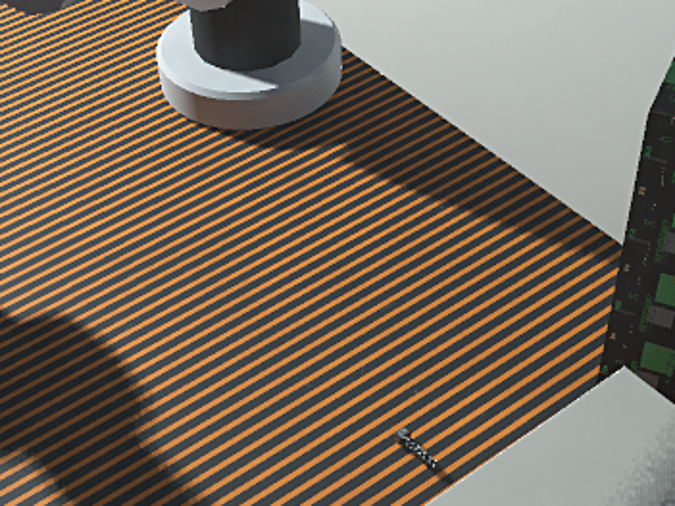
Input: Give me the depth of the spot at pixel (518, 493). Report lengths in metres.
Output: 0.571 meters
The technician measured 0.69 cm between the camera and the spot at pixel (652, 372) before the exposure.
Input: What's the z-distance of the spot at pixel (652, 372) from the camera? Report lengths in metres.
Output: About 0.69 meters, going by the photo. Is 0.69 cm a typo?
